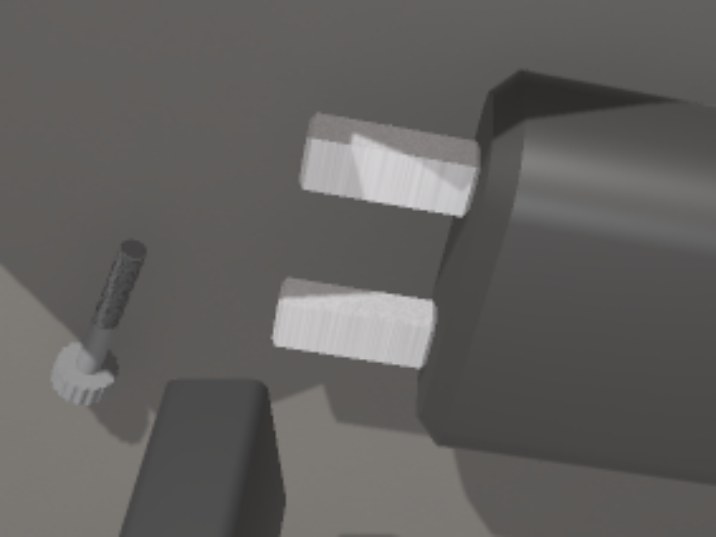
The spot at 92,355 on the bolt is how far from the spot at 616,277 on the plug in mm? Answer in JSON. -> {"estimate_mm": 64}
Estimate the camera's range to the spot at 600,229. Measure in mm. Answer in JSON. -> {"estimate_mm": 112}
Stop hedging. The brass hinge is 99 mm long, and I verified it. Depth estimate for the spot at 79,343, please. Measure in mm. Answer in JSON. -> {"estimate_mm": 155}
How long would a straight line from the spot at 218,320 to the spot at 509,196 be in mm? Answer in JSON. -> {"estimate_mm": 52}
